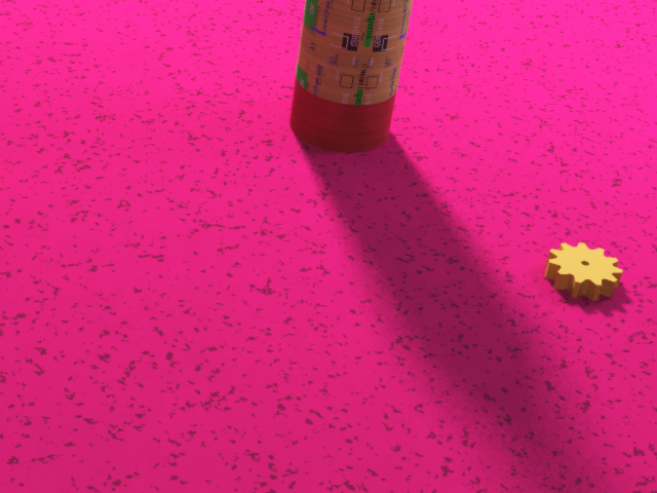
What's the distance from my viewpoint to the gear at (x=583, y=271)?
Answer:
About 95.7 cm.
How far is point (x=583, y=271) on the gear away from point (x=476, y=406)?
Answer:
About 15.8 cm.
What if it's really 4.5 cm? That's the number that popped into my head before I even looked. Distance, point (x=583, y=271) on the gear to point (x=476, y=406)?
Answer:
About 15.8 cm.
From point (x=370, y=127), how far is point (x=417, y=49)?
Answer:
About 19.2 cm.
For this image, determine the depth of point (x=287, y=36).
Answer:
About 122.3 cm.
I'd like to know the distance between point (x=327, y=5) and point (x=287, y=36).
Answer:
About 21 cm.
